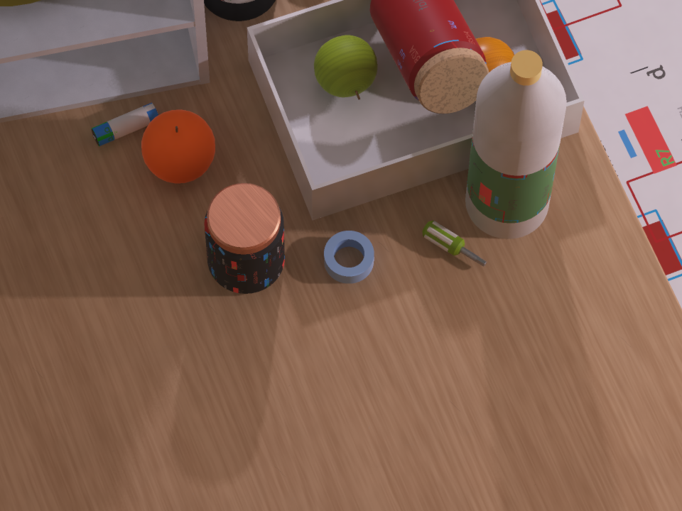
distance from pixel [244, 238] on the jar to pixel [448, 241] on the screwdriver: 23 centimeters.
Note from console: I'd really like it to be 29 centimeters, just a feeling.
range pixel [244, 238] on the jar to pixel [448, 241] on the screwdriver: 23 centimeters.
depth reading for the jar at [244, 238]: 291 centimeters.
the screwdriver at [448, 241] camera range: 301 centimeters.
